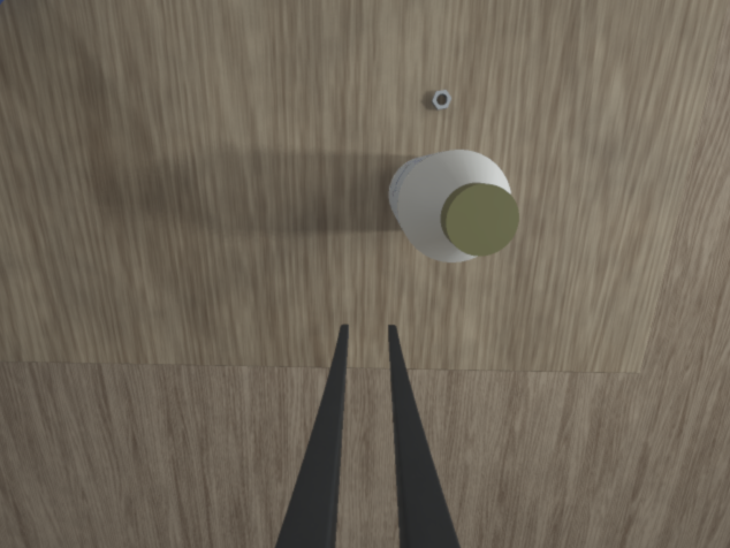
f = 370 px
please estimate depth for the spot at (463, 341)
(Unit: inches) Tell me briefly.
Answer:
Looks like 13.8 inches.
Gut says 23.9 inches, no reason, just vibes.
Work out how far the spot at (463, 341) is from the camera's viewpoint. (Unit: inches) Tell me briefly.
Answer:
13.8 inches from the camera.
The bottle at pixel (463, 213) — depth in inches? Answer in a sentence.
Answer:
I'd say 6 inches.
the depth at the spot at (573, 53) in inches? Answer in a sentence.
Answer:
The spot at (573, 53) sits about 11.2 inches away.
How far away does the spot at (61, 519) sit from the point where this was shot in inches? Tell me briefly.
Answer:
Maybe 51.6 inches.
